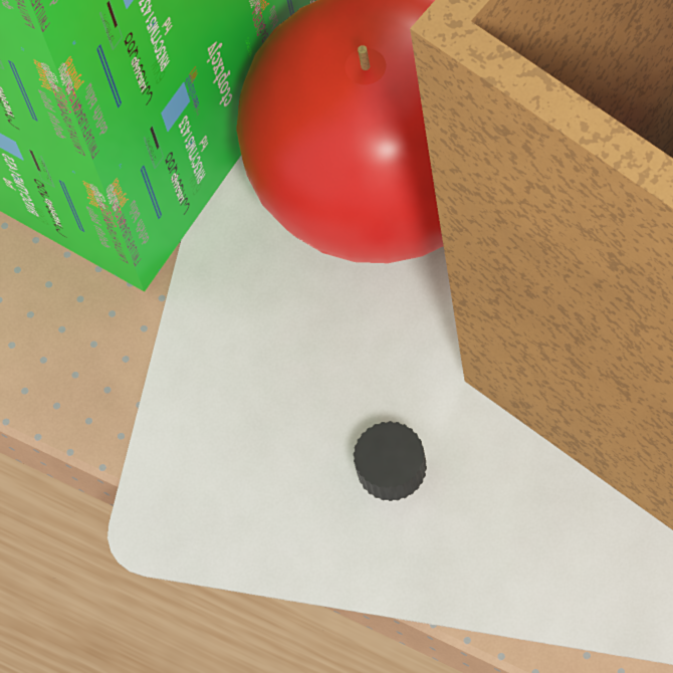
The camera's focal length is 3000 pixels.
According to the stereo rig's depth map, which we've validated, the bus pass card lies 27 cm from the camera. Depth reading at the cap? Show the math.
Actual size ≈ 2.0 cm
Edges: (355, 469), (424, 452)
Size in pixels = √((424 - 355)² + (469 - 452)²) = 71 px
Distance = focal length · actual size / size in pixels = 3000 · 2.0 / 71 = 84.5 cm
